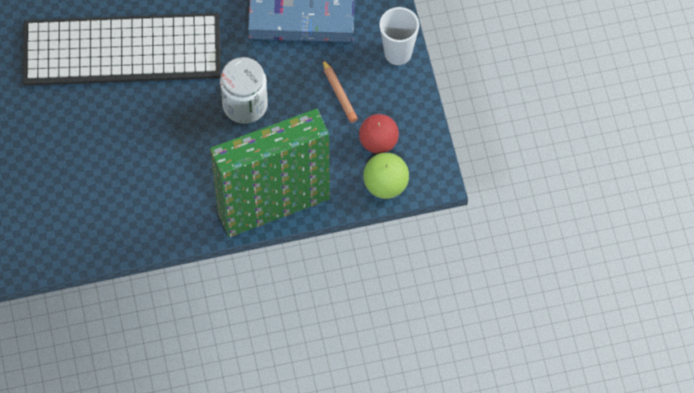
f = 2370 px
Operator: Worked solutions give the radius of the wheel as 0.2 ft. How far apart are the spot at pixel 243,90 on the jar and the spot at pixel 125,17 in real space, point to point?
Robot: about 1 ft
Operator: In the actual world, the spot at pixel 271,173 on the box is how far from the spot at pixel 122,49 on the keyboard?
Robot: about 1.6 ft
